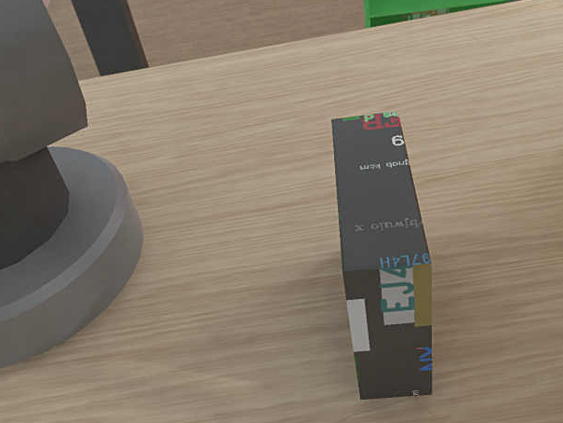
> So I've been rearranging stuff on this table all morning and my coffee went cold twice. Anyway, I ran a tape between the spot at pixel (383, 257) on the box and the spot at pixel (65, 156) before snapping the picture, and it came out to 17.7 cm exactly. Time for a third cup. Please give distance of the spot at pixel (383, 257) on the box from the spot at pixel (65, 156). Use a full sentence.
A string stretched from the spot at pixel (383, 257) on the box to the spot at pixel (65, 156) would measure 17.7 cm.
